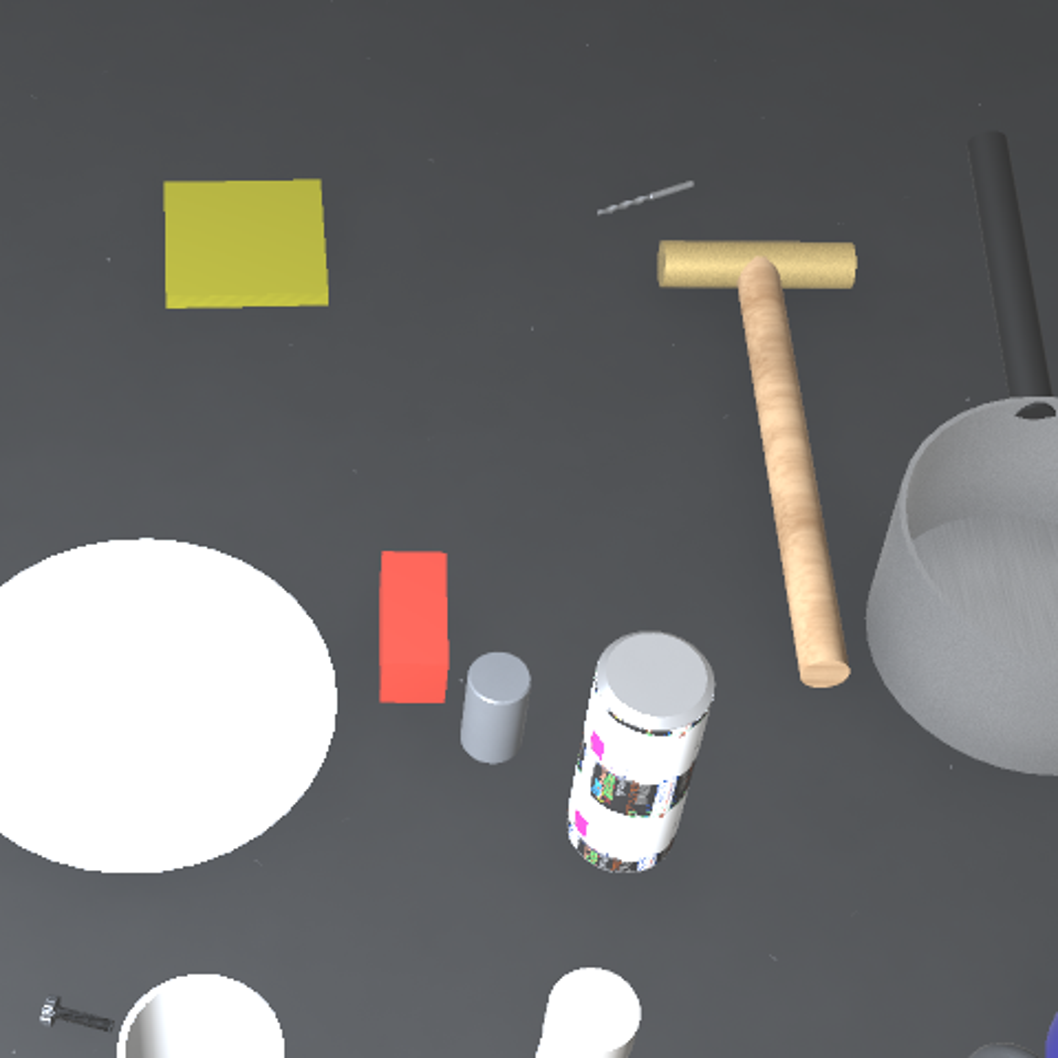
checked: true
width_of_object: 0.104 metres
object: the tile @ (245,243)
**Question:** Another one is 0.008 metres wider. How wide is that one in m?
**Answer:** 0.112

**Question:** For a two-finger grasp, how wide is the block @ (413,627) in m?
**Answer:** 0.038

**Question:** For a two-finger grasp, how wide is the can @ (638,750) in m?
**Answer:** 0.058

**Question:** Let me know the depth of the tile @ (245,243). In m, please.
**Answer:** 1.599

